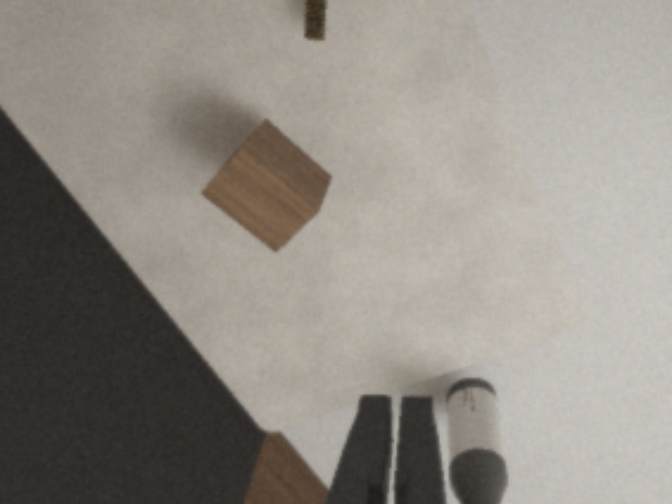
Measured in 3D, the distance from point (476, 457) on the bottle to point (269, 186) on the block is 11.4 inches.
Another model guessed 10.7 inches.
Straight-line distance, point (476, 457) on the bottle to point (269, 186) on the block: 11.4 inches.
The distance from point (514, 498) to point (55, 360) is 25.5 inches.
